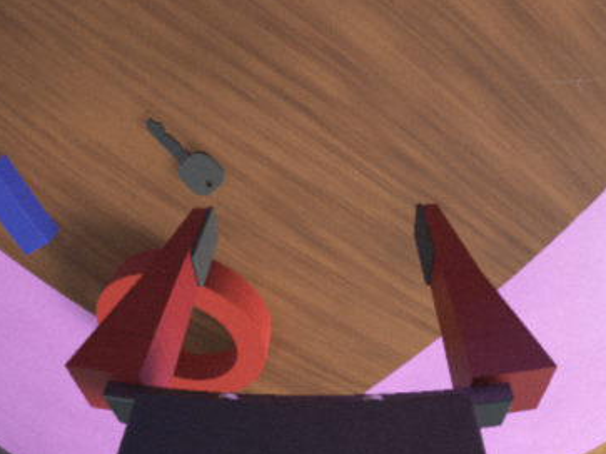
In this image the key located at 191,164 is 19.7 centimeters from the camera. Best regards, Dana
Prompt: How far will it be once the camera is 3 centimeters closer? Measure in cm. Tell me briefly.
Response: It works out to 16.7 centimeters.

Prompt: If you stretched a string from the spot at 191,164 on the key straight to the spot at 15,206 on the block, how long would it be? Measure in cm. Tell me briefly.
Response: It comes to 10.1 centimeters.

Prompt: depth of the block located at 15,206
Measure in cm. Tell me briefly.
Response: 20.8 centimeters from the camera.

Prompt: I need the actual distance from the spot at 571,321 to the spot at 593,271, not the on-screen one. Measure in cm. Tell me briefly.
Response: It comes to 3.8 centimeters.

